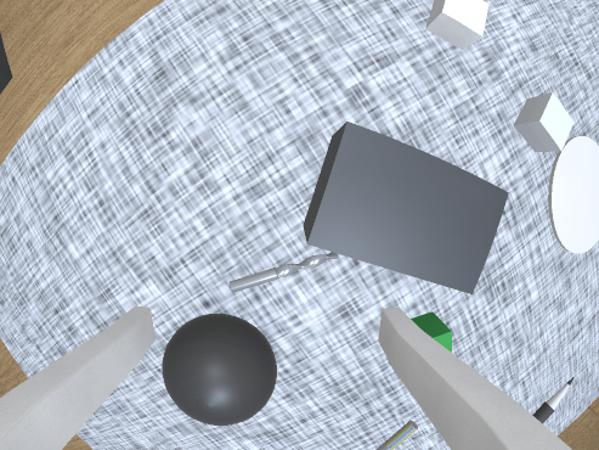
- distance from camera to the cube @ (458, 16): 135 millimeters.
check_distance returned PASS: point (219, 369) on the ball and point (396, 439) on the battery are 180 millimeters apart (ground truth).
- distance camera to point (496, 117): 177 millimeters.
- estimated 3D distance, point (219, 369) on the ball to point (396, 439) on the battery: 180 millimeters.
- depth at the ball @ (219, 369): 134 millimeters.
